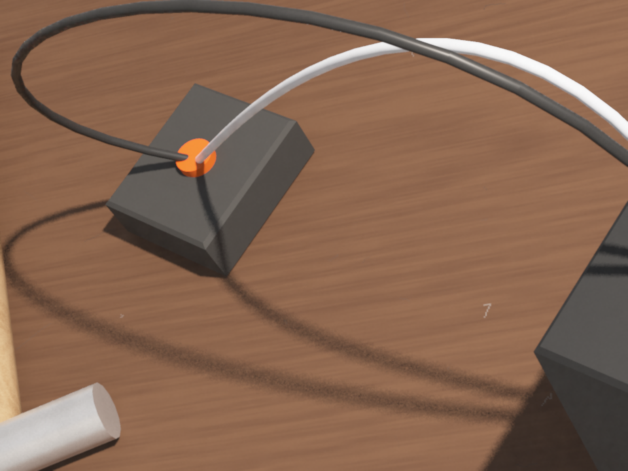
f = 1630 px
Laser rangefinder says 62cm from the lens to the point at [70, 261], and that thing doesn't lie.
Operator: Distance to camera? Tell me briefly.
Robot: That's 62cm.
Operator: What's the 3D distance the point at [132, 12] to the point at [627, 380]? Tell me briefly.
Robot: I get 15.4cm.
